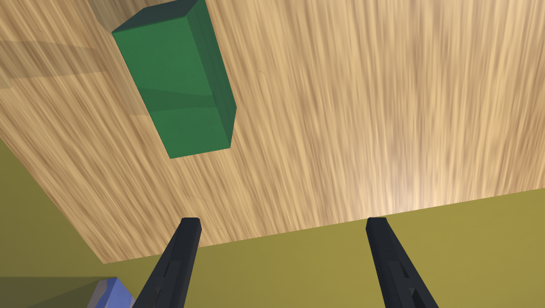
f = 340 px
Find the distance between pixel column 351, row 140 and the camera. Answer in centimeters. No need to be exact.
29 cm
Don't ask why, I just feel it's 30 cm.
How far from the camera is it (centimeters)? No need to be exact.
29 cm
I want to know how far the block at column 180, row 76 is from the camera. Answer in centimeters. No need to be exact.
19 cm
